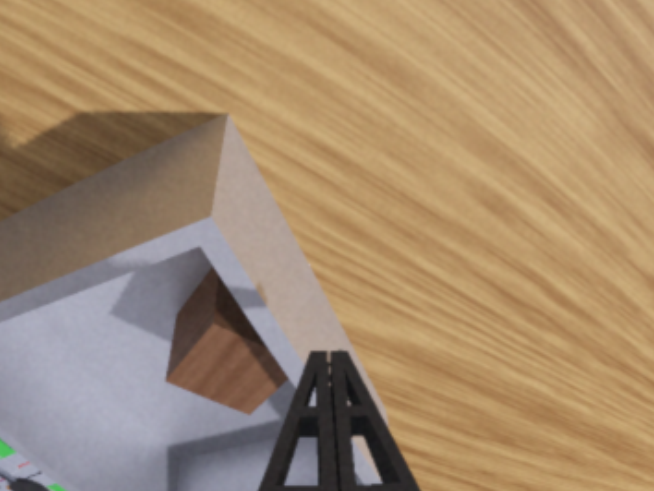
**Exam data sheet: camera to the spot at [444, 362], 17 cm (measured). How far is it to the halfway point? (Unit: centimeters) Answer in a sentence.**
Going by the figure you gave, it's 8.5 cm.

